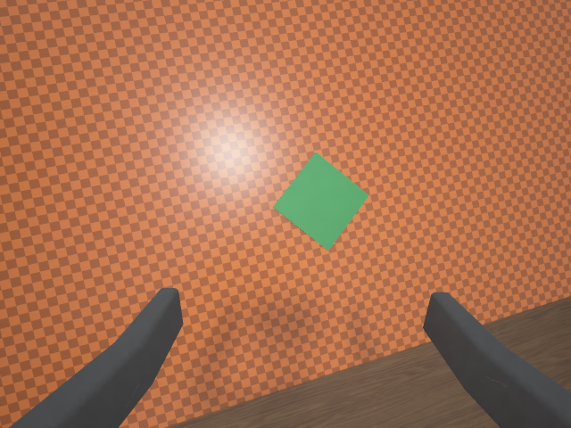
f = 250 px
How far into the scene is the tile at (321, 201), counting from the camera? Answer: 10.8 in
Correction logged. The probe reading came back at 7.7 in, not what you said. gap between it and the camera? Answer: 7.7 in
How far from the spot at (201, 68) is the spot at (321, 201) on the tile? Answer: 5.2 in
